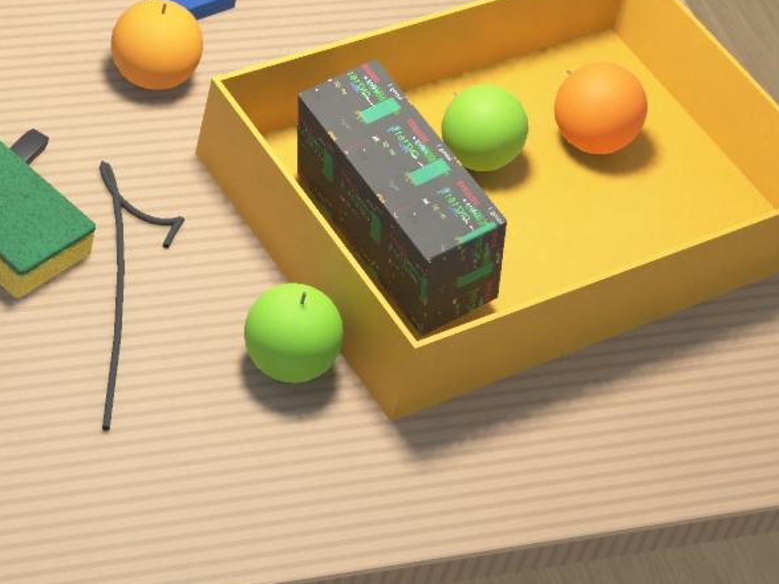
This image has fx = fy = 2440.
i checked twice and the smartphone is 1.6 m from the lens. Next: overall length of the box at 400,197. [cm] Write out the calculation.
Distance from the camera: about 166.1 cm
Edges: (318, 85), (483, 305)
Span in pixels = sqrt((483 - 318)^2 + (305 - 85)^2) = 275 px
Real span = distance from the camera * span in pixels / focal length = 166.1 * 275 / 2440 = 18.7 cm
